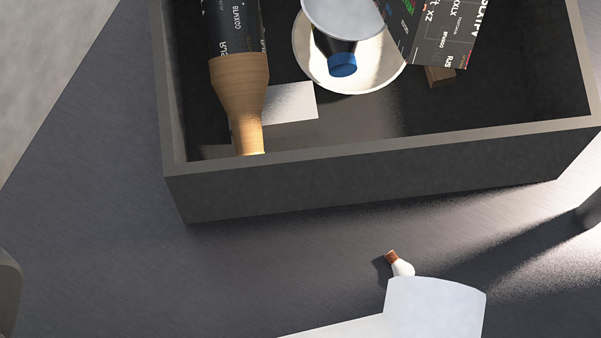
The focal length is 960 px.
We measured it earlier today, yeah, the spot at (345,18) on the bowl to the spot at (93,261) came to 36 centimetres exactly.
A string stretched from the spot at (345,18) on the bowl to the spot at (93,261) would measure 36 centimetres.
